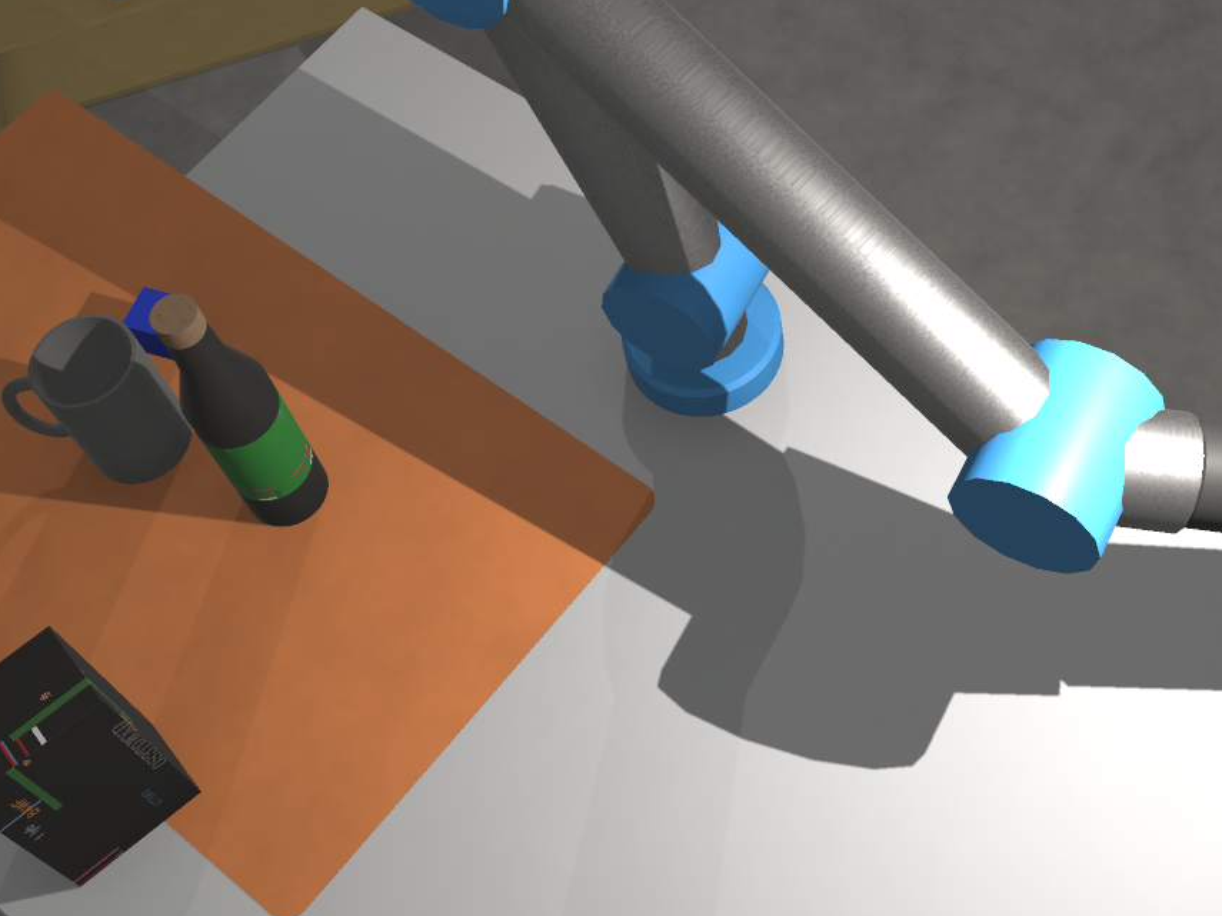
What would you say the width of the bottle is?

0.058 m.

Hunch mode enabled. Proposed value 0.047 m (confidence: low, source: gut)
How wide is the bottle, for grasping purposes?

0.058 m.

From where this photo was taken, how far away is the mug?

1.243 m.

